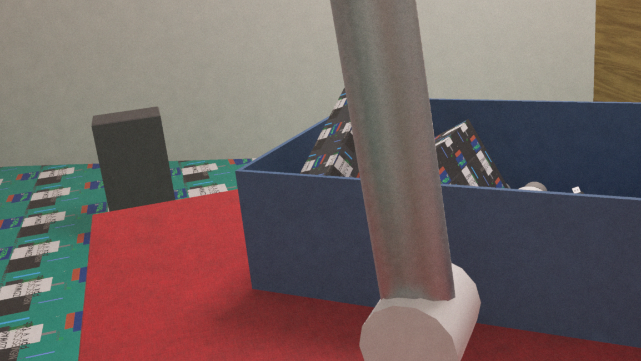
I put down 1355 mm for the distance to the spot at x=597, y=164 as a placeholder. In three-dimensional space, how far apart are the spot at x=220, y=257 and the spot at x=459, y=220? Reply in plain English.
~427 mm

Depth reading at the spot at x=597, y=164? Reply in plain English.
Close to 1125 mm.

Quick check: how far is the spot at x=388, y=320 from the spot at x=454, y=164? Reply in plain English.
That's roughly 403 mm.

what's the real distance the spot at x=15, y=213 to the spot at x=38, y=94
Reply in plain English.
About 901 mm apart.

